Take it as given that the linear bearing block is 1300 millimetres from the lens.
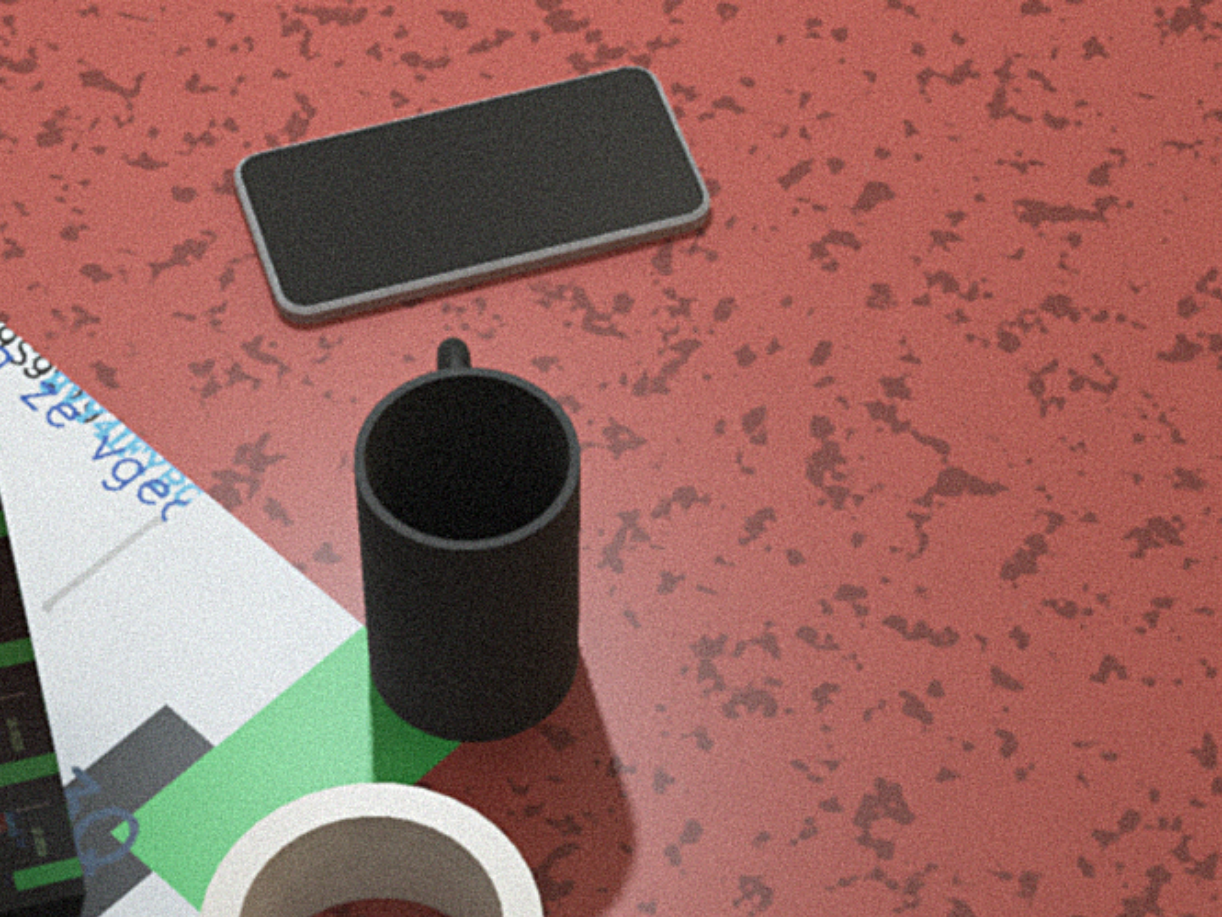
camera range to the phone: 1253 millimetres.
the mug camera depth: 1079 millimetres.
